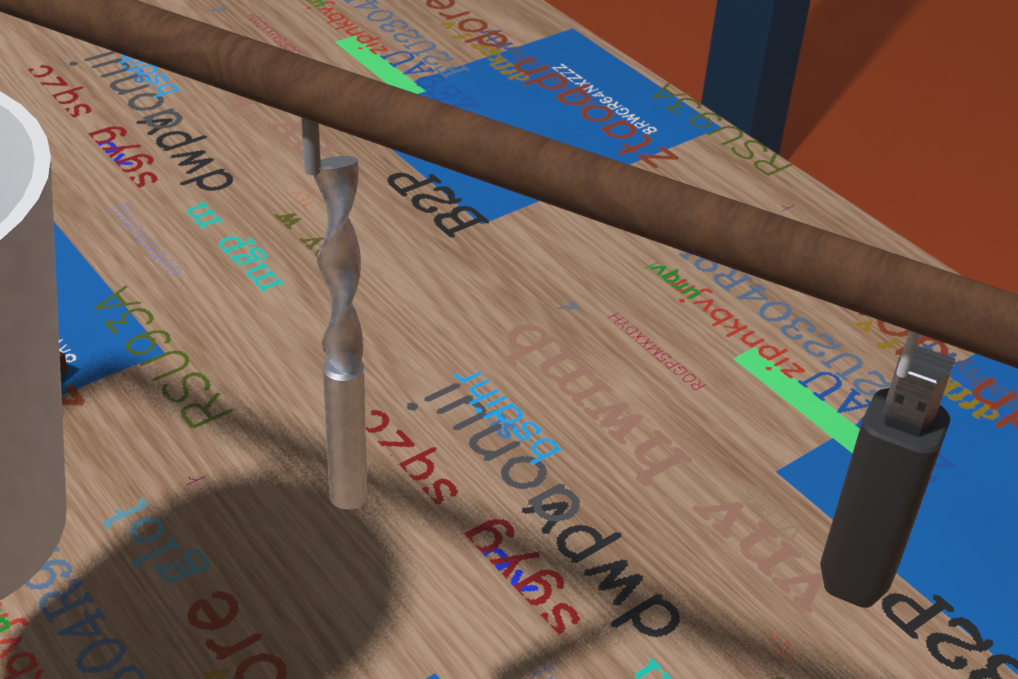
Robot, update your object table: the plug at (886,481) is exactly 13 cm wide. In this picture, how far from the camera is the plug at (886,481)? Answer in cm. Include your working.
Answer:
13 cm can't be right, so I'll go by the picture.
Actual size ≈ 1.3 cm
Endpoints: (850, 462), (925, 489)
Apparent size = √((925 - 850)² + (489 - 462)²) = 80 px
Focal length ≈ 1400 px
Distance = focal length · actual size / apparent size = 1400 · 1.3 / 80 = 22.8 cm
